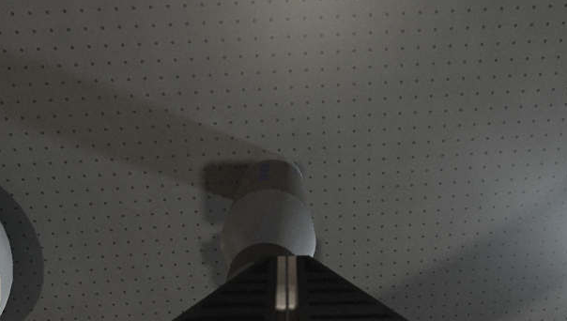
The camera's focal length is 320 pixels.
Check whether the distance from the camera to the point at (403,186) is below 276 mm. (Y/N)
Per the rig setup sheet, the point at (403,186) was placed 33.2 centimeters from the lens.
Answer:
N
